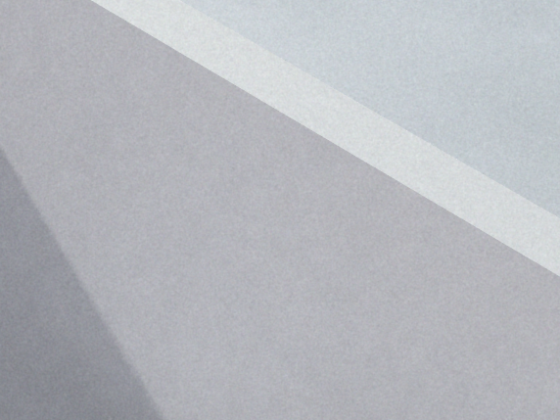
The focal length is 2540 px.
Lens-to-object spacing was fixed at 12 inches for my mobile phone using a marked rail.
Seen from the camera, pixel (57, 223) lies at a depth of 20 inches.
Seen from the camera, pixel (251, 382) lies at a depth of 19 inches.
